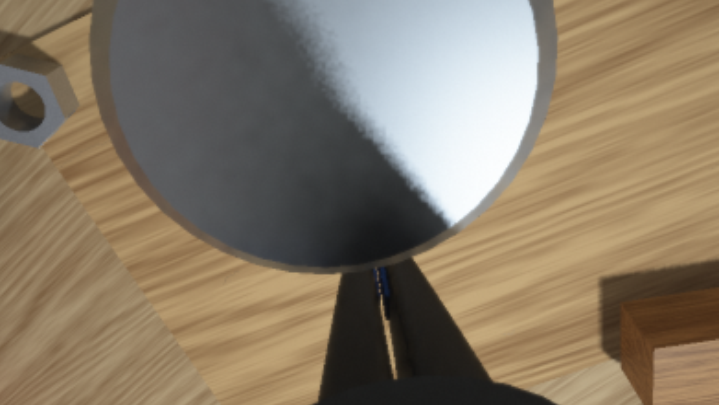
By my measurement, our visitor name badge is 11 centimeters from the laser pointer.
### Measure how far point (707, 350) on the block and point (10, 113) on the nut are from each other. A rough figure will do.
Roughly 26 centimeters.

